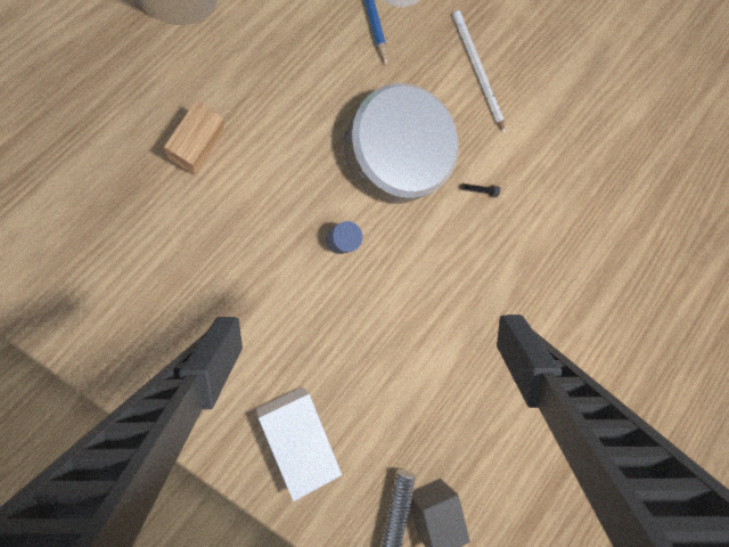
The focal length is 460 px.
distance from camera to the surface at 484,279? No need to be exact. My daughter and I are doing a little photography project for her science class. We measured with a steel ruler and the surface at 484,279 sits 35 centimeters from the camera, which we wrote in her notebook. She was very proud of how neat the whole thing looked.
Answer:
35 centimeters.
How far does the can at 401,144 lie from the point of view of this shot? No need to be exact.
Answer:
Roughly 30 centimeters.
